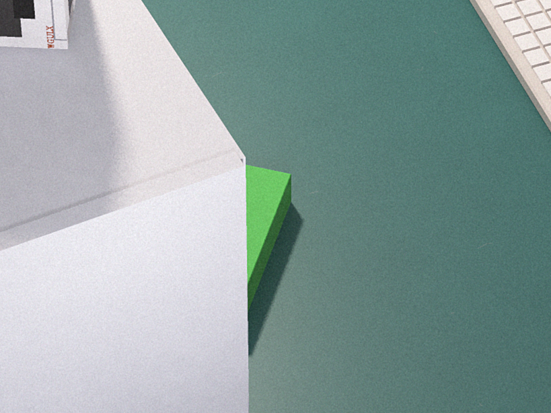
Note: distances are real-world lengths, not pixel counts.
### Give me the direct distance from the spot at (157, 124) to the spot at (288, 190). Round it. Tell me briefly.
I'd say 64 centimetres.

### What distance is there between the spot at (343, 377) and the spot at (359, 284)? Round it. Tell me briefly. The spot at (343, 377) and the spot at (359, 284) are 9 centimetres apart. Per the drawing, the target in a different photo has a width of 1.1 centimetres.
It comes to 9 centimetres.

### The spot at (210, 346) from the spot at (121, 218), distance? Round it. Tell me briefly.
14 centimetres

